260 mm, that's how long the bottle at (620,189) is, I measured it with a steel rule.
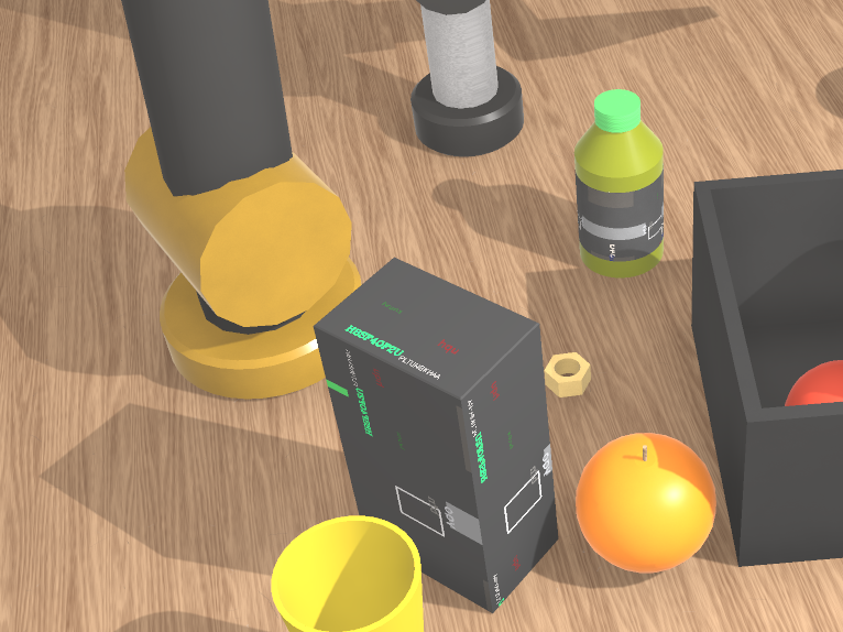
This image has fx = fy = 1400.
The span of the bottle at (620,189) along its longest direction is 260 mm.
